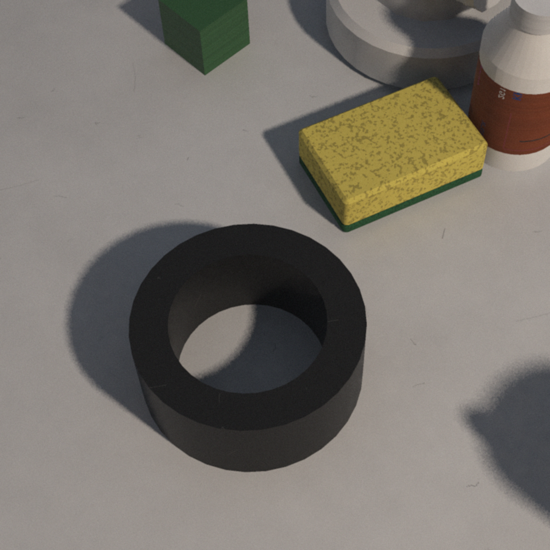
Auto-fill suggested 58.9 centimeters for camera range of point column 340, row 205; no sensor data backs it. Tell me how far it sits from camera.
60.5 centimeters

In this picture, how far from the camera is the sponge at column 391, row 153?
61.3 centimeters

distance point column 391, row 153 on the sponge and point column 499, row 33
8.5 centimeters

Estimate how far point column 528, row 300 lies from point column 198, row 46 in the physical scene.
24.3 centimeters

